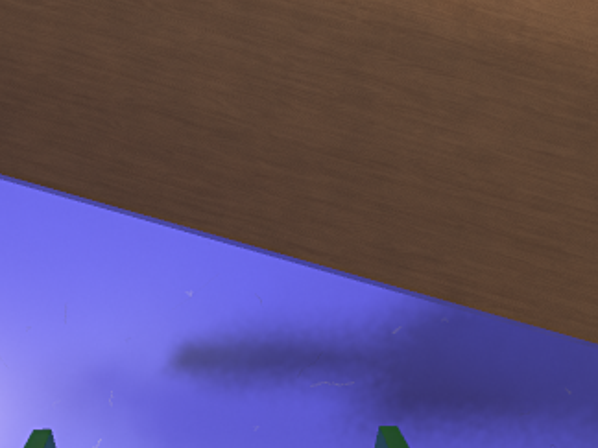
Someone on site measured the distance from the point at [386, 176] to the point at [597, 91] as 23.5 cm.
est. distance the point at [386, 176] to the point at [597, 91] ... 23.5 cm.
